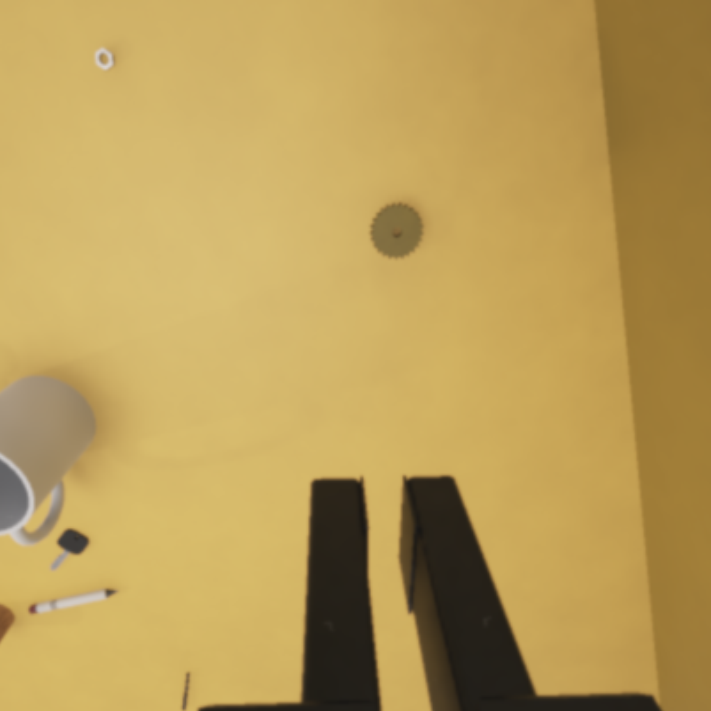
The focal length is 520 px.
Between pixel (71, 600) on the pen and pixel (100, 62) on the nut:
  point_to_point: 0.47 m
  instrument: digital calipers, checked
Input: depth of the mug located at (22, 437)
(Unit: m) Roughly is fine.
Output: 0.34 m
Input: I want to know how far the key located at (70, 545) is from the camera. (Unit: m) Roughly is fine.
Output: 0.47 m
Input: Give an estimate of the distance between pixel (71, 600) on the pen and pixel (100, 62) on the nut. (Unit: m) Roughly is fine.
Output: 0.47 m
